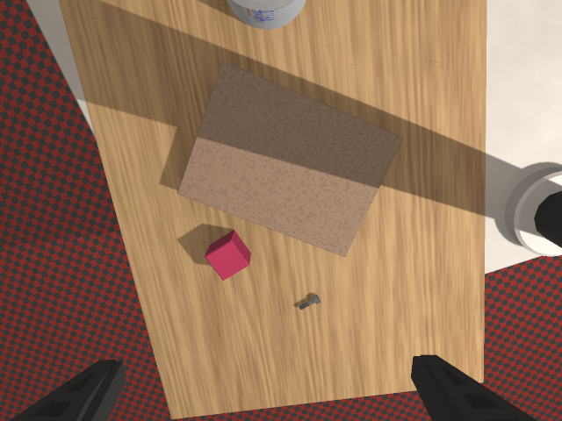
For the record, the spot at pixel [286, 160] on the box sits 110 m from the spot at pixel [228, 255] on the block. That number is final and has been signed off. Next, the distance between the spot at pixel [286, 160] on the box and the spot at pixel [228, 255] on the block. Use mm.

Roughly 108 millimeters. The 110 m figure must have the wrong number or unit.

